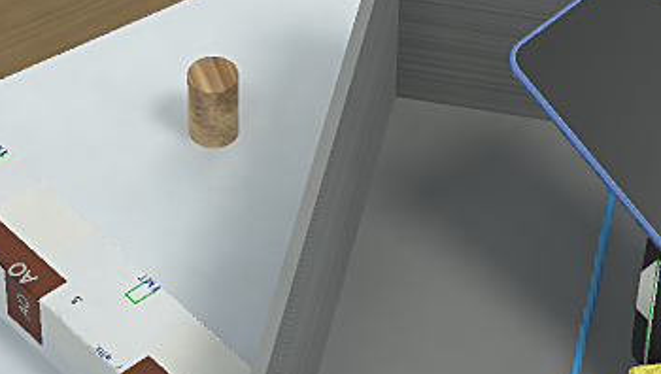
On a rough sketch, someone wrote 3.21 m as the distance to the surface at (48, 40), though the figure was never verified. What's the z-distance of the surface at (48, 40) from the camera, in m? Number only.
2.83
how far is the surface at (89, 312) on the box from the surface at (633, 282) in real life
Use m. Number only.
0.24
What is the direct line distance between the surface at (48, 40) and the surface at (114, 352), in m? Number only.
1.35
